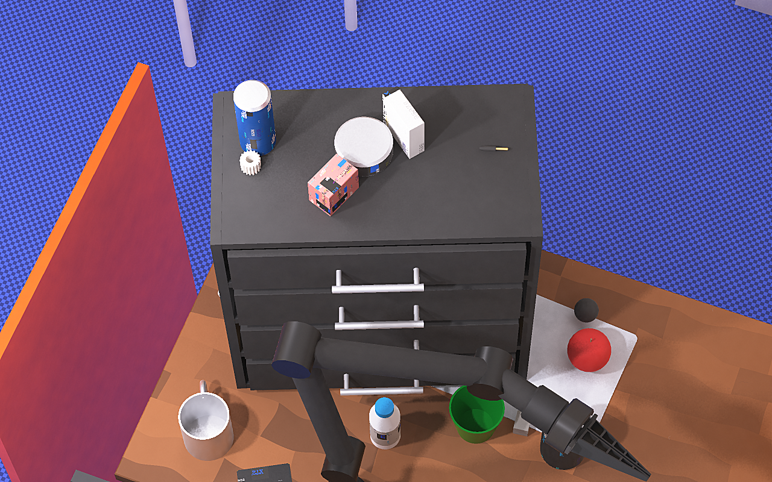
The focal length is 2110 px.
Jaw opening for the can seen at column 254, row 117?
0.05 m

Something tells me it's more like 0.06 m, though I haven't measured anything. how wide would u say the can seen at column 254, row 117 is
0.05 m

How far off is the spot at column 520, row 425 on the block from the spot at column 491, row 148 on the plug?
0.55 m

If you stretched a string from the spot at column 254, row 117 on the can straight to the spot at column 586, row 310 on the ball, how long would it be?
0.78 m

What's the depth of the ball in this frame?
3.49 m

